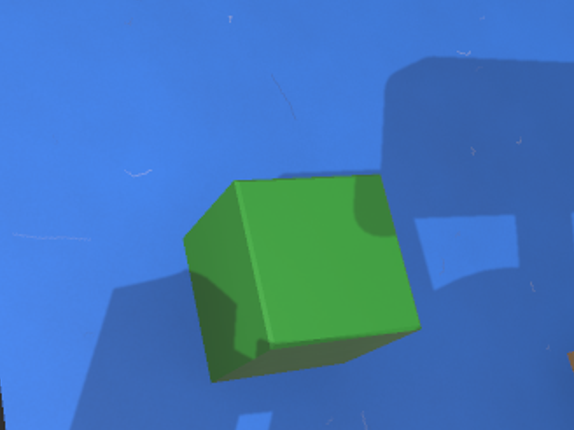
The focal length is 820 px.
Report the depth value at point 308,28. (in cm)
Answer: 24.9
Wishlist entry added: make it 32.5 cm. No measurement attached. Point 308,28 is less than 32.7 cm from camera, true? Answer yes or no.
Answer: Yes.
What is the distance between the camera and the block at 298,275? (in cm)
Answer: 17.2
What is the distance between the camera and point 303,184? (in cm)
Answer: 18.1
